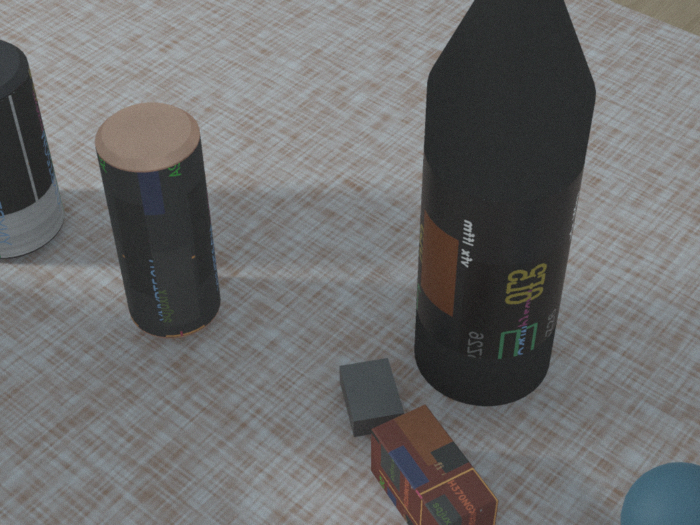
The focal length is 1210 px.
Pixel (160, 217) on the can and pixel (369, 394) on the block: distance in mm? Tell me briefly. I'd say 144 mm.
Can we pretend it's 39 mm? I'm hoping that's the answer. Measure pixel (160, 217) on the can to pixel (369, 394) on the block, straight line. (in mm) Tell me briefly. My estimate is 144 mm.
